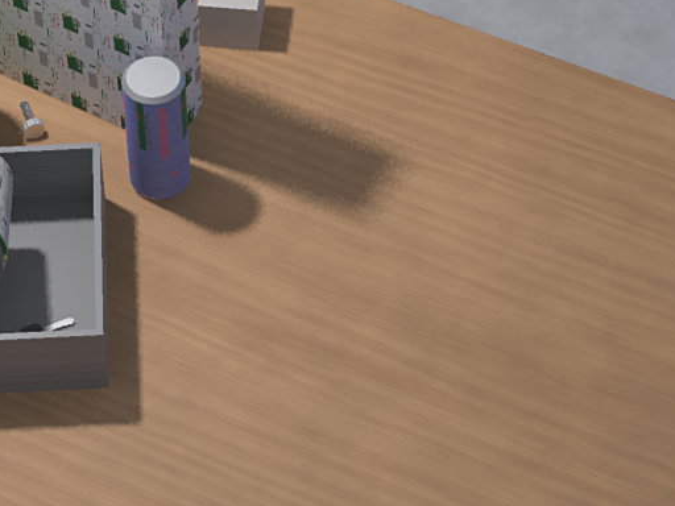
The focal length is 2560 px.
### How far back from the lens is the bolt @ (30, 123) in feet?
Around 7.3 ft.

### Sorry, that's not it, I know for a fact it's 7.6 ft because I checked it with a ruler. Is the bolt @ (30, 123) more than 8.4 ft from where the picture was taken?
No.

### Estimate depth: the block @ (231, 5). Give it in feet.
Around 7.7 ft.

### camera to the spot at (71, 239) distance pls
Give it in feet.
Around 7.4 ft.

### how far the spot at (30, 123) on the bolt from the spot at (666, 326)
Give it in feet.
Around 2 ft.

